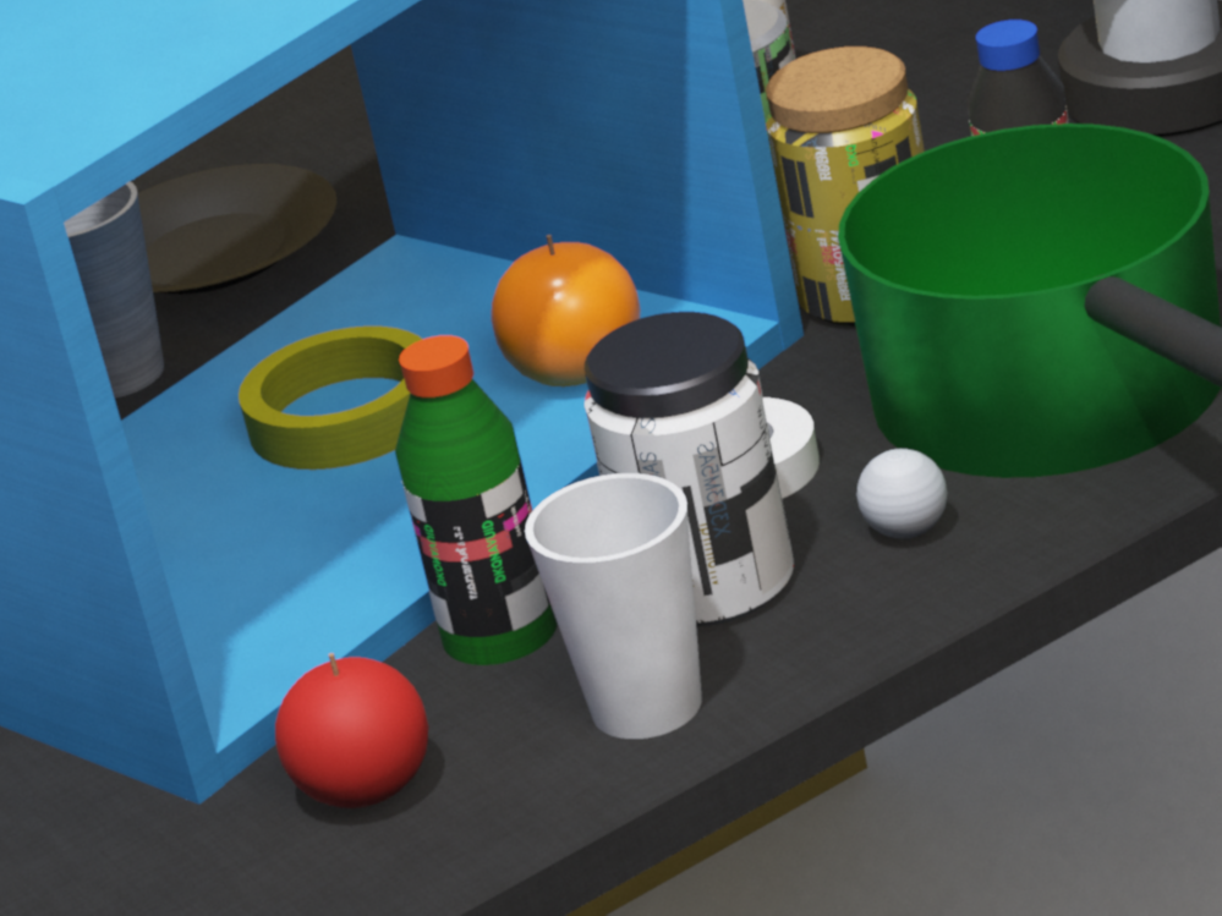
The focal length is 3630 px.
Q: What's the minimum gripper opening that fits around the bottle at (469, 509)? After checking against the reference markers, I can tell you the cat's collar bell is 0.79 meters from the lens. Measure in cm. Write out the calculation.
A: Depth ≈ 157.7 cm
Endpoints: (410, 513), (526, 486)
Span in pixels = √((526 - 410)² + (513 - 486)²) = 119 px
Physical span = depth · span in pixels / focal length = 157.7 · 119 / 3630 = 5.2 cm
